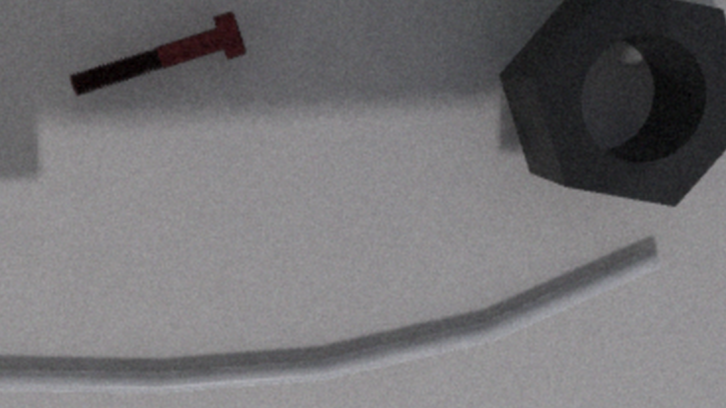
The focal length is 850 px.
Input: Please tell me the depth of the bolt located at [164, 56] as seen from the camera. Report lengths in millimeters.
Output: 136
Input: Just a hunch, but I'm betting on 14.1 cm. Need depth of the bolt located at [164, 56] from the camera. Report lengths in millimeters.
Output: 136
